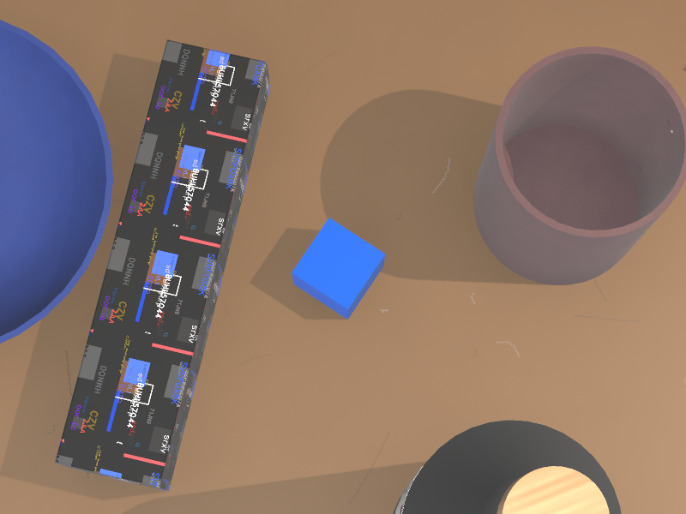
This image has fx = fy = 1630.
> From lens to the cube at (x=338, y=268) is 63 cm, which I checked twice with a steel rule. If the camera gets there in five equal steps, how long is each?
12.6 cm
